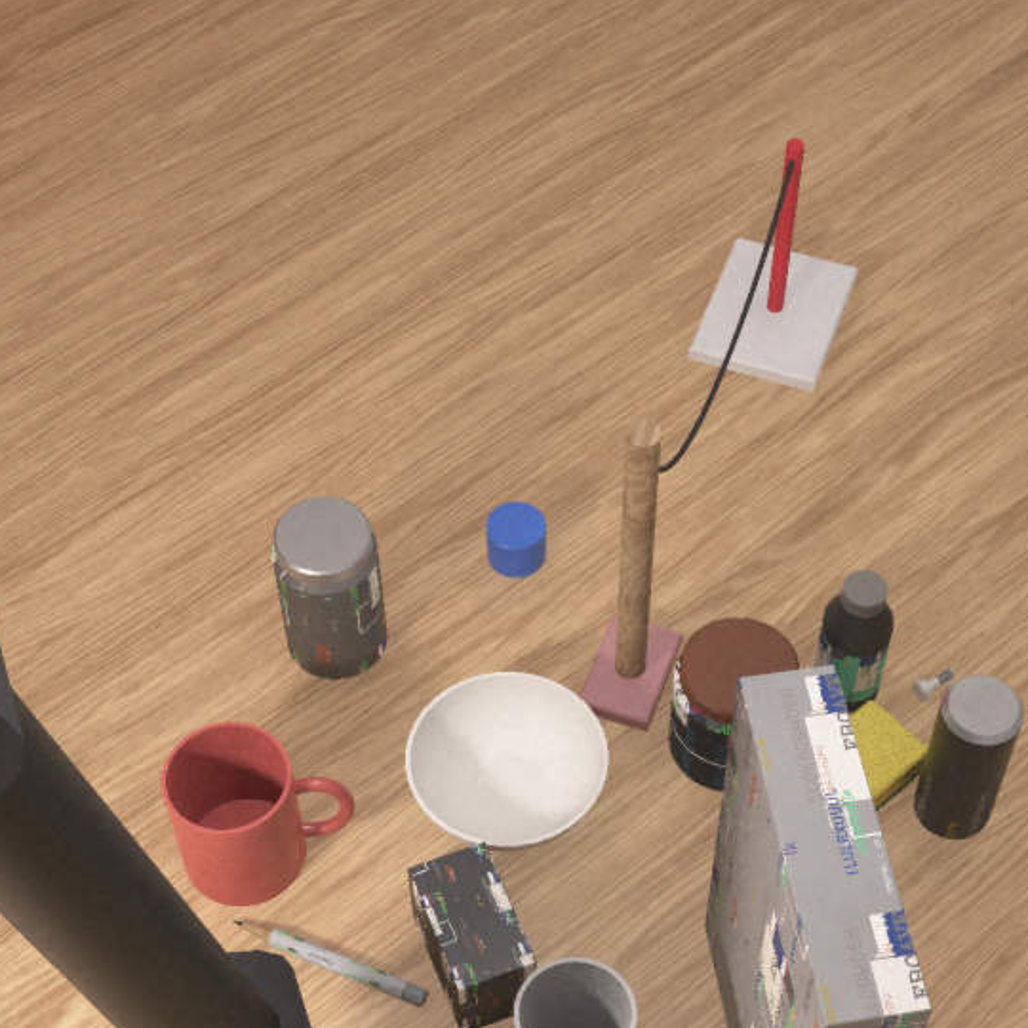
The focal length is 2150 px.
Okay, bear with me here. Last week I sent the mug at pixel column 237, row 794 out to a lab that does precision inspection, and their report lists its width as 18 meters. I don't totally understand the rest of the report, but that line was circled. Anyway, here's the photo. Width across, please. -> Roughly 0.11 meters. The 18 meters figure must have the wrong number or unit.
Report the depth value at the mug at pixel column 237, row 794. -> 1.47 meters or so.
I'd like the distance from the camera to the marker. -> 1.4 meters from the camera.
